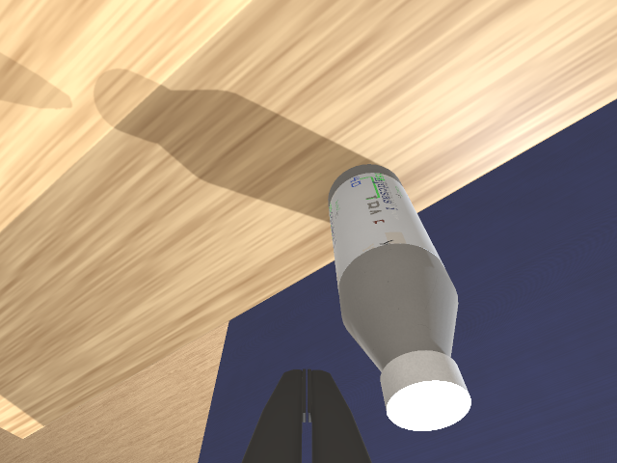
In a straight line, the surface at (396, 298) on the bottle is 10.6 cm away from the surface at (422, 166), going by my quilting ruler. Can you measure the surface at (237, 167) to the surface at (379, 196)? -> I get 8 cm.
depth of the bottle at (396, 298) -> It's 12.6 cm away.
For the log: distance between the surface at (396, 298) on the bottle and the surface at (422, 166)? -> Based on your figure, 10.6 cm.
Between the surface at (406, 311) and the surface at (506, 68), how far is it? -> 13.3 cm
